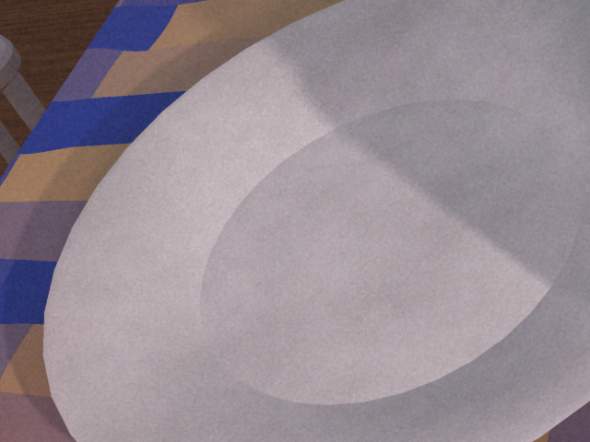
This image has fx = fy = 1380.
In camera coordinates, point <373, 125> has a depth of 41 cm.
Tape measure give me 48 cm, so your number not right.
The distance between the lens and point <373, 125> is 48 cm.
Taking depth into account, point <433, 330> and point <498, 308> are 2 cm apart.
